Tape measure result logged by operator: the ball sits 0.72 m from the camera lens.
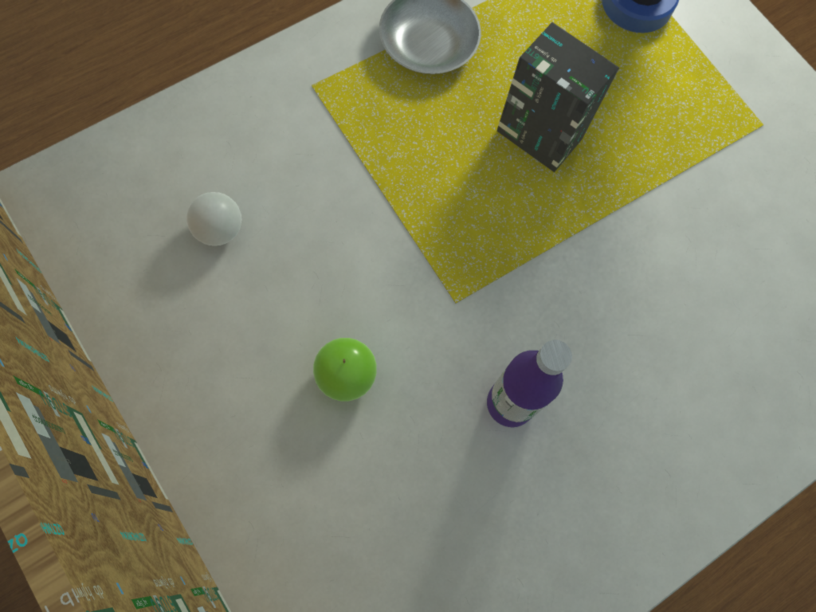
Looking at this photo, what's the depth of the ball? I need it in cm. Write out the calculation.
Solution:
Depth = 72.0 cm (from the question)
No estimate is needed, so the answer is 72.0 cm.
